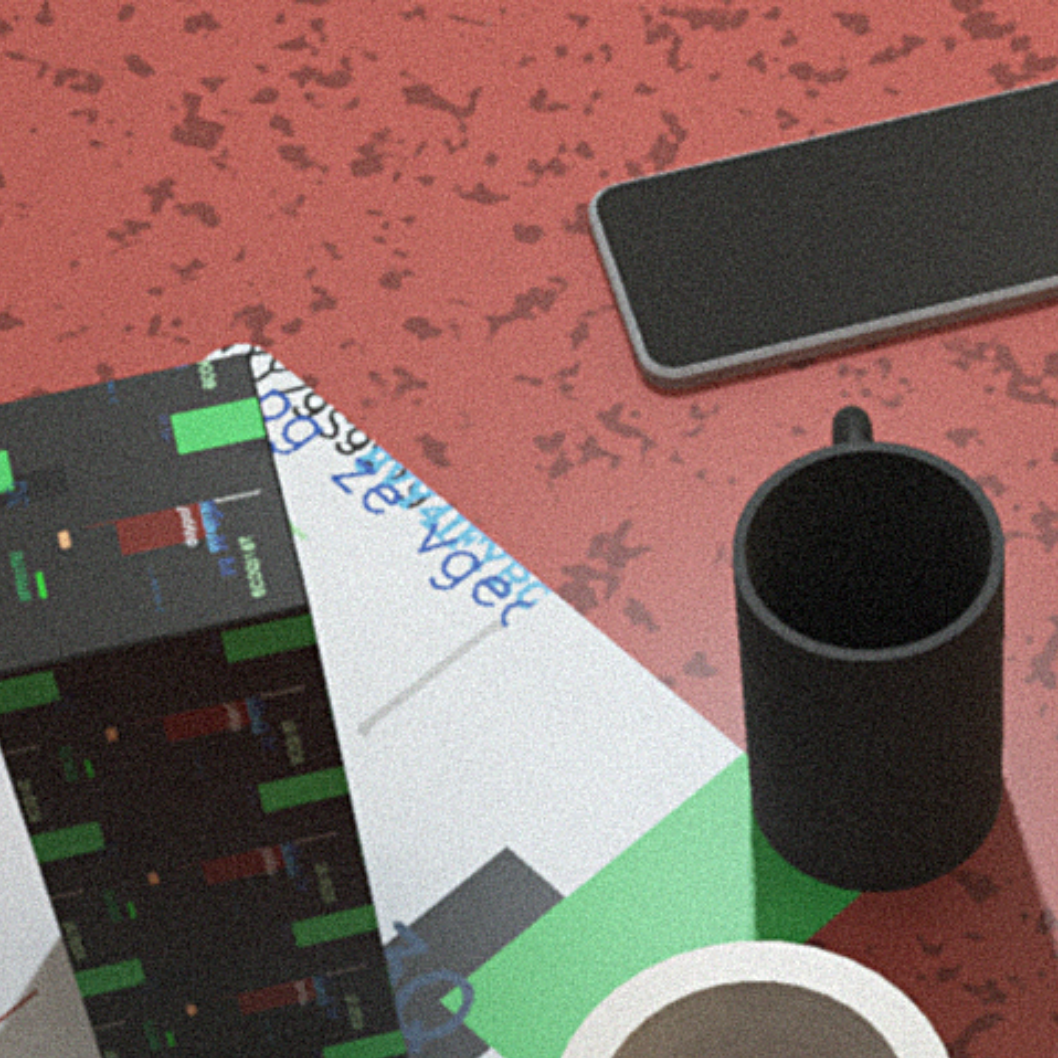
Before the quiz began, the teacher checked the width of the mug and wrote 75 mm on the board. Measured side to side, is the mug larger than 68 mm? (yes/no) yes
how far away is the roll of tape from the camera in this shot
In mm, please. approx. 1277 mm
